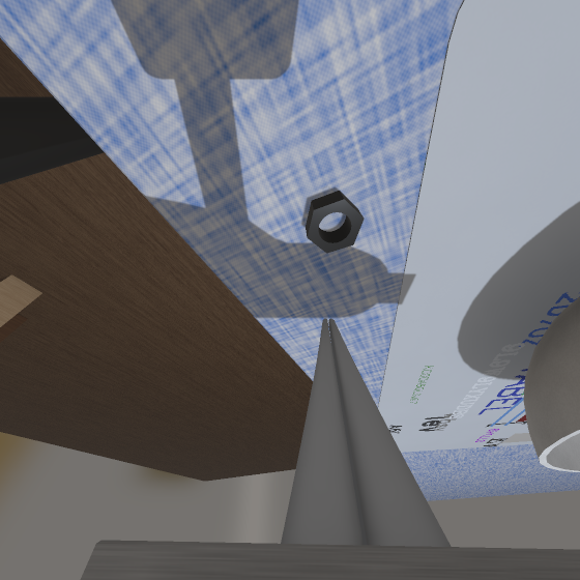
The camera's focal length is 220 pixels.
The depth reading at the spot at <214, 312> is 133.7 cm.
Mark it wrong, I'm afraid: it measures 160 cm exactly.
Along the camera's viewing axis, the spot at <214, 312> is 160 cm out.
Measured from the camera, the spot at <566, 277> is 13.7 cm away.
